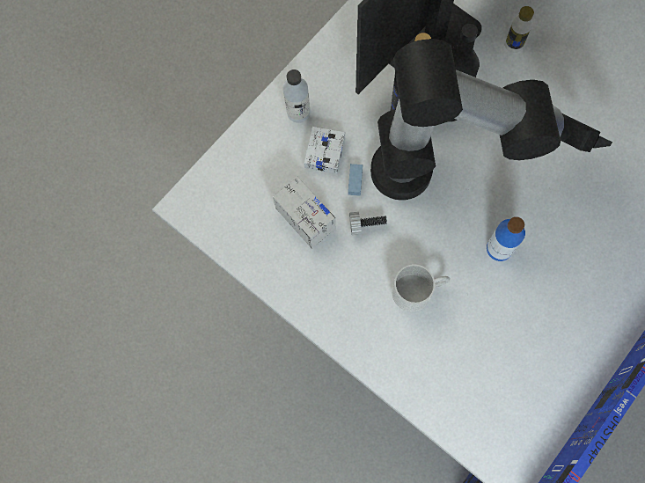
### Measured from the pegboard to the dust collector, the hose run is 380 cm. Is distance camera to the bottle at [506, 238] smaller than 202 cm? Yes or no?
Yes.

